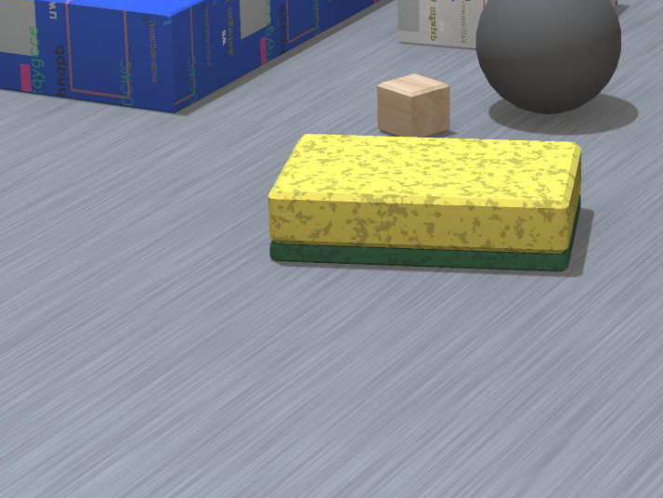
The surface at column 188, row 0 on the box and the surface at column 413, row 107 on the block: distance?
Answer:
About 11 cm apart.
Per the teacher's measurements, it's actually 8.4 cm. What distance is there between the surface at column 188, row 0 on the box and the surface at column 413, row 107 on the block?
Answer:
That's given as 8.4 cm.
